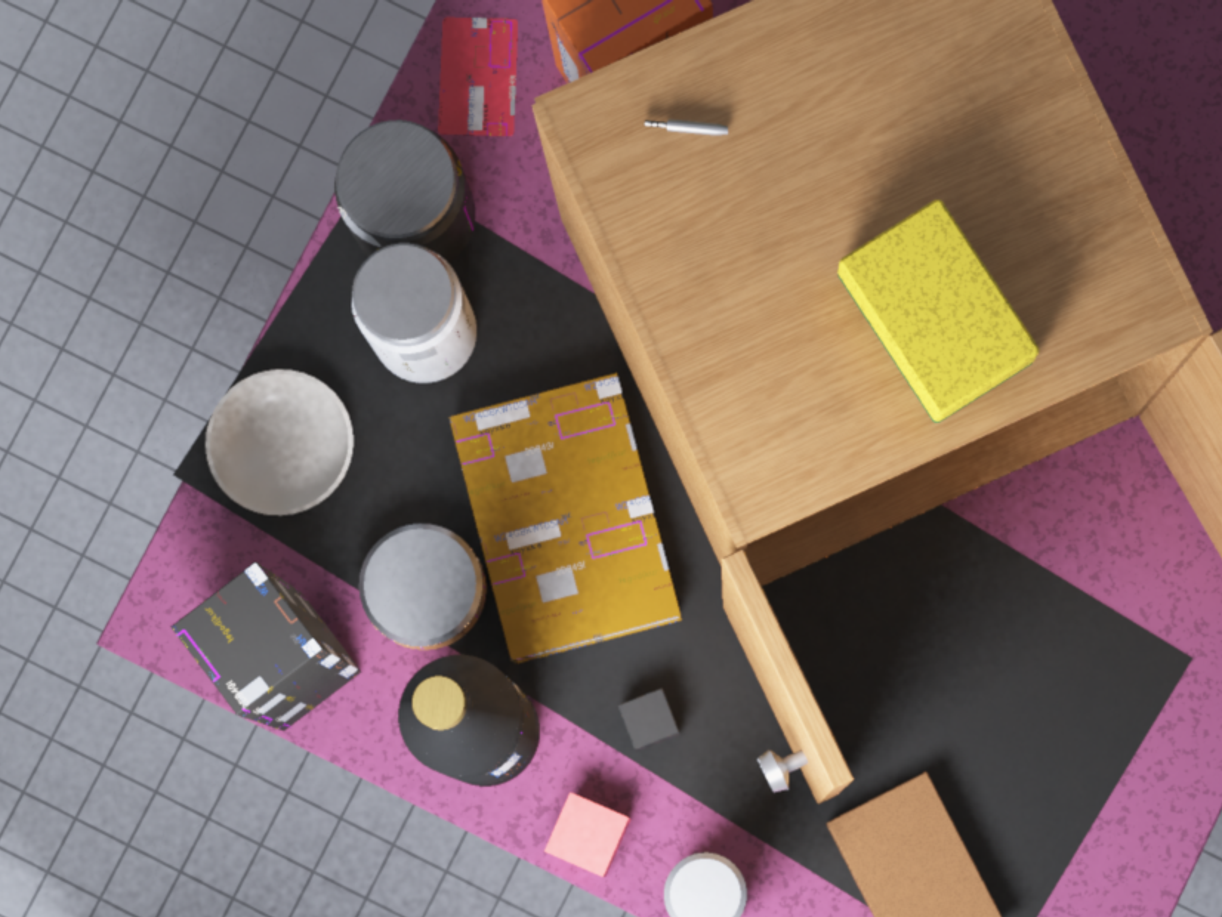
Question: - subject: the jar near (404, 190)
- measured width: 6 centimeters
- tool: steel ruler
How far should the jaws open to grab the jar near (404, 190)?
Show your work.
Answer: True size: about 6.0 cm (your figure)
So the width is 6.0 cm.
